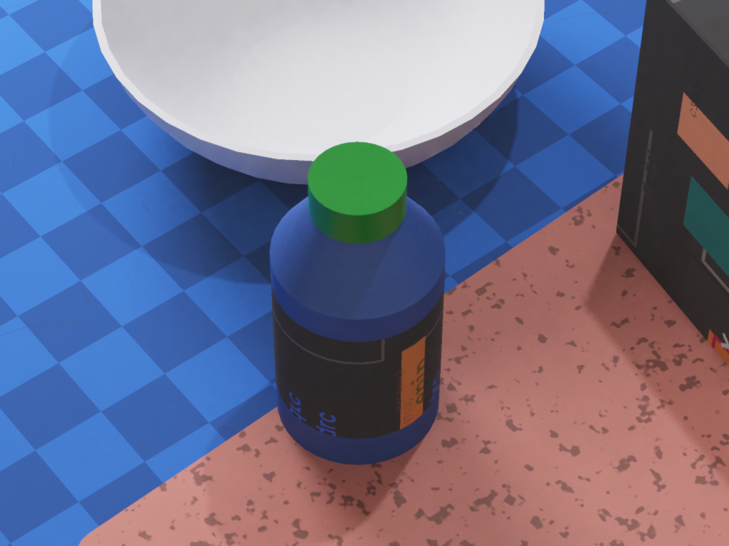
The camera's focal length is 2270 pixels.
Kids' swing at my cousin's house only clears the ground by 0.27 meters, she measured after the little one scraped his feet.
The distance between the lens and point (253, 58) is 0.87 meters.
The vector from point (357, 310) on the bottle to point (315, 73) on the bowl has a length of 0.19 meters.
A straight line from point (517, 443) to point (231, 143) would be 0.14 meters long.
